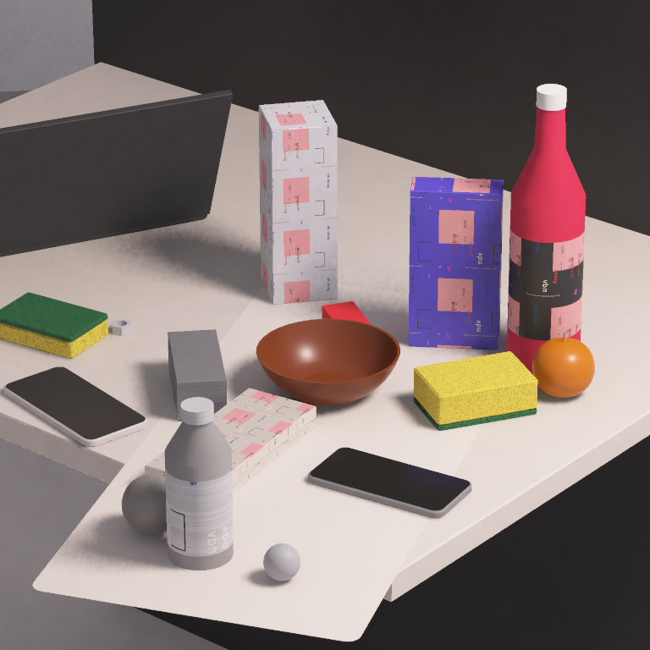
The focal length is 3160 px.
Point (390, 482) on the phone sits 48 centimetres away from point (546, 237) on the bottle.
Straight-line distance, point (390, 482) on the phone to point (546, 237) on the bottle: 48 centimetres.
